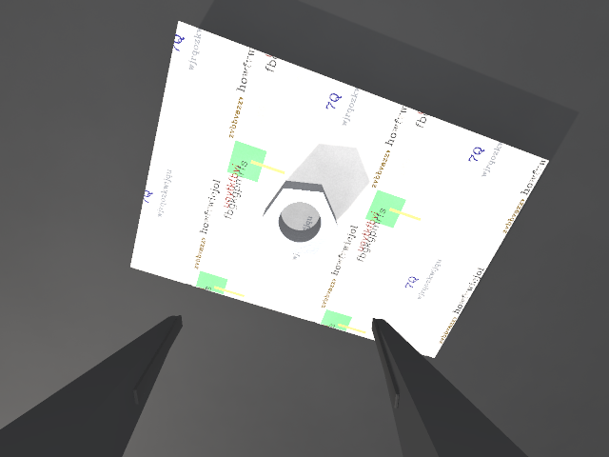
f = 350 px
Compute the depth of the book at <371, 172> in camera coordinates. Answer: The depth at the book at <371, 172> is 0.216 m.
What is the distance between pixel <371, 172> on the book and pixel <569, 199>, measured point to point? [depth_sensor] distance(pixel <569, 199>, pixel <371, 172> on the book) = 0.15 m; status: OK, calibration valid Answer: Measured point to point, pixel <371, 172> on the book and pixel <569, 199> are 0.15 m apart.
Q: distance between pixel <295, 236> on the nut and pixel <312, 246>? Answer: The distance from pixel <295, 236> on the nut to pixel <312, 246> is 0.014 m.
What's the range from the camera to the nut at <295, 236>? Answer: Measured from the camera, the nut at <295, 236> is 0.223 m away.
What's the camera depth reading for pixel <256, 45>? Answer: The distance from the camera to pixel <256, 45> is 0.22 m.
